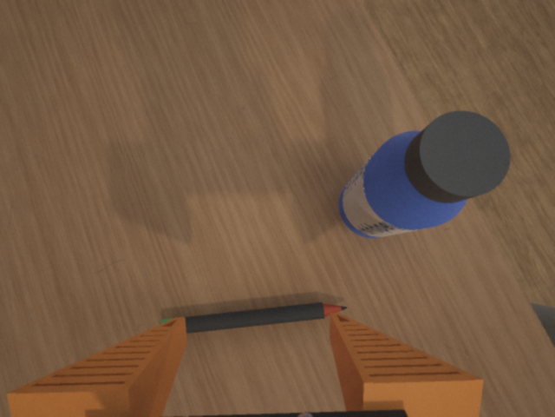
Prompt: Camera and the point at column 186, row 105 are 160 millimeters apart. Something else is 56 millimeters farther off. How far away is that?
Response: 216 millimeters

